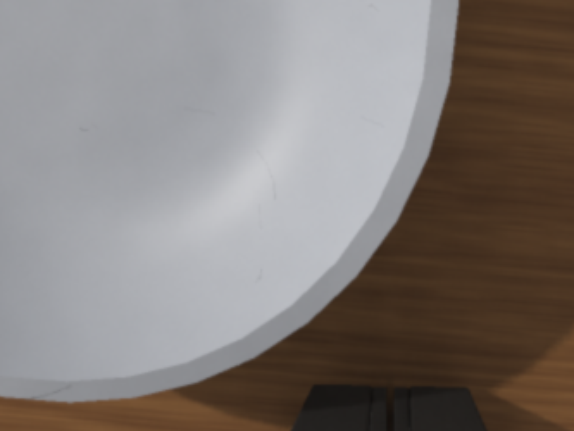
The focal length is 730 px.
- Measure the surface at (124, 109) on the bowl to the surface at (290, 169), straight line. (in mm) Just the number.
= 25
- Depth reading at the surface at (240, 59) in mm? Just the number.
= 101
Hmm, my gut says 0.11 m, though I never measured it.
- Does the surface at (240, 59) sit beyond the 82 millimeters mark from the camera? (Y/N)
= Y
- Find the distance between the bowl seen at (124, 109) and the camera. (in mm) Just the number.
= 105
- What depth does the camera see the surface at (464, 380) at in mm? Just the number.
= 113
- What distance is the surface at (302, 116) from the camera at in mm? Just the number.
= 99
